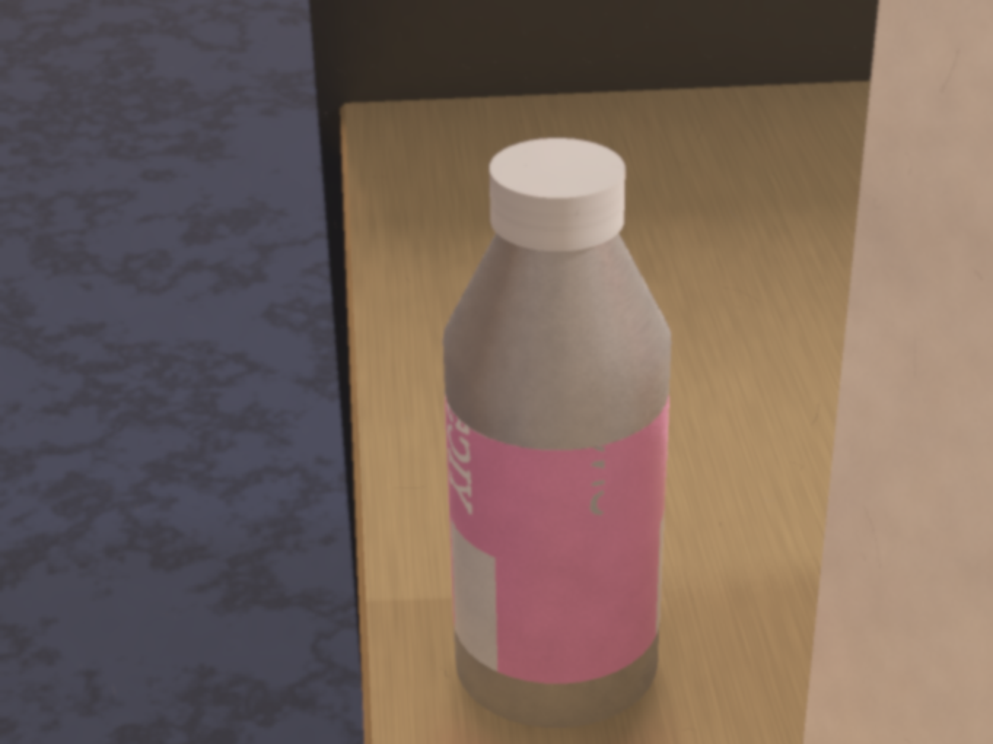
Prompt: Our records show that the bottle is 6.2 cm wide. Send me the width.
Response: 6.2 cm

